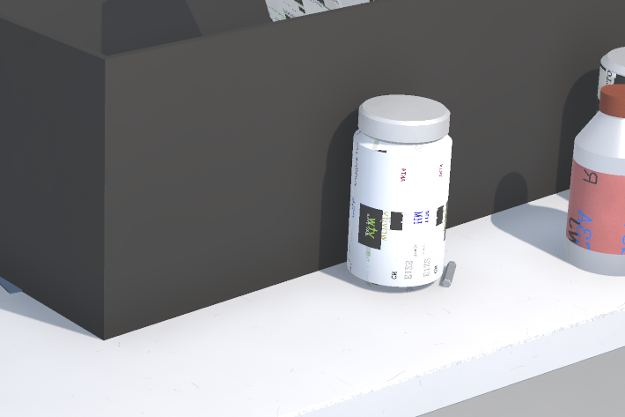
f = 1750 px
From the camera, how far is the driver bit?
About 110.4 centimeters.
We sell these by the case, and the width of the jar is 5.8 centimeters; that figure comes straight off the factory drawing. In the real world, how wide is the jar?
5.8 centimeters wide.
